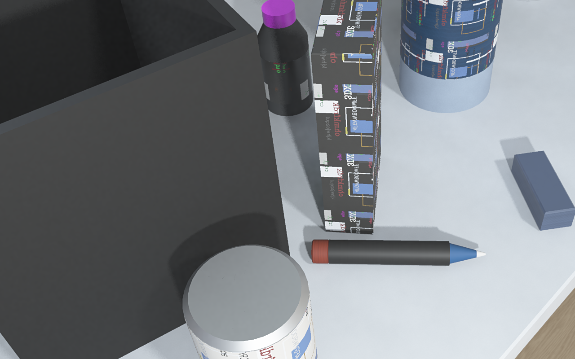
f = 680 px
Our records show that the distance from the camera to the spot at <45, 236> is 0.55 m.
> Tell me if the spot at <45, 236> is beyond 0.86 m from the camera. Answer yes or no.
no
